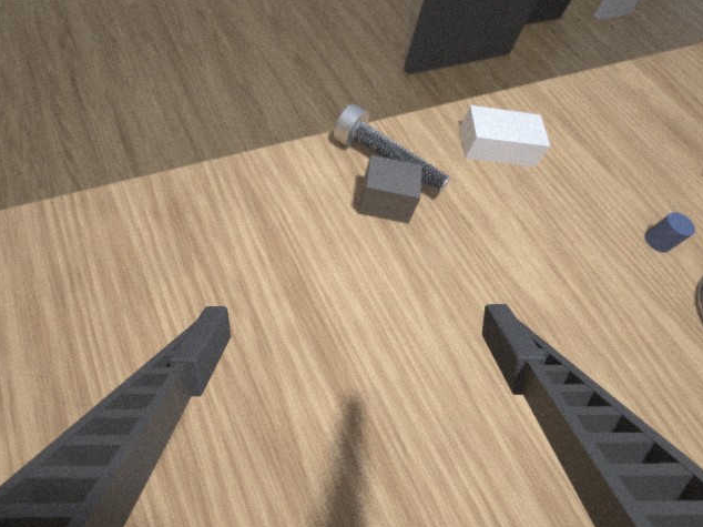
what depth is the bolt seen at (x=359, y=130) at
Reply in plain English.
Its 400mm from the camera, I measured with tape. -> Using the given value, 400mm.
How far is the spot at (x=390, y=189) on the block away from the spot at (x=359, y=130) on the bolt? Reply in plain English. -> I get 81mm.
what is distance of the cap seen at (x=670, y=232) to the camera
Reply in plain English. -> The depth is 397mm.
